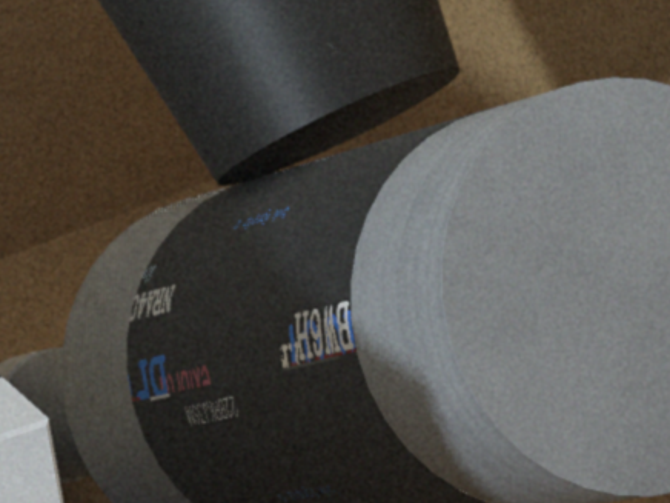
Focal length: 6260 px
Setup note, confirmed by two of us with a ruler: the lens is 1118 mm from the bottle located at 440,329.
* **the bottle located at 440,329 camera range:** 1118 mm.
